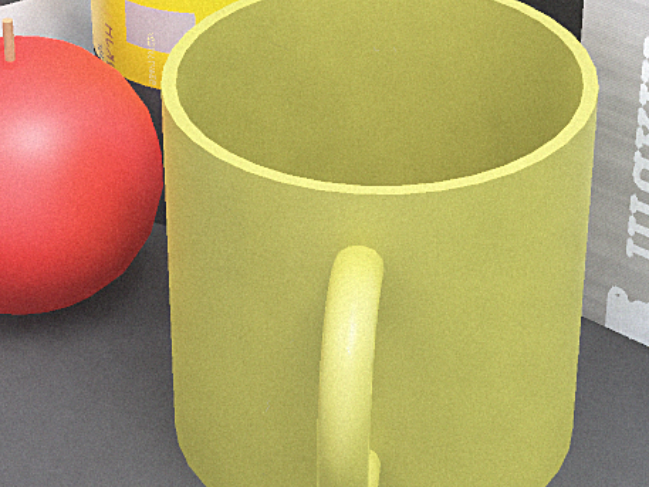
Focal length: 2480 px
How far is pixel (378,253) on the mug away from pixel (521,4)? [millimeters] 84
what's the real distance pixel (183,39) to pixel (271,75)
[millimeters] 33
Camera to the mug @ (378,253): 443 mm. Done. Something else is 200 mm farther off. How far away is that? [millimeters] 643
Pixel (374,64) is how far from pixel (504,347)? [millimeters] 78
